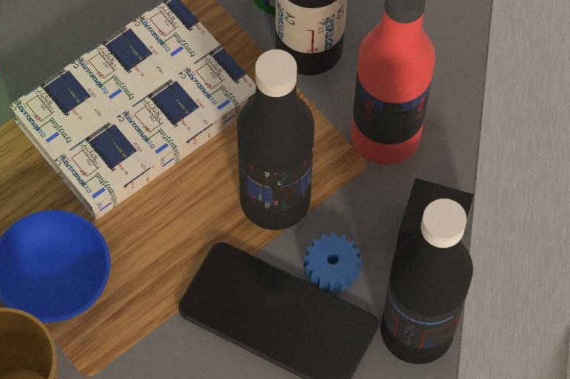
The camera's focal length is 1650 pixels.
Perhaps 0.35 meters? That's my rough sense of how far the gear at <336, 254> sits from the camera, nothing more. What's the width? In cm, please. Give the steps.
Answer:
Depth: about 136.1 cm
Opposite edges: (304, 262), (361, 262)
Apparent size = 361 - 304 = 57 px
Physical size = depth * apparent size / focal length = 136.1 * 57 / 1650 = 4.7 cm
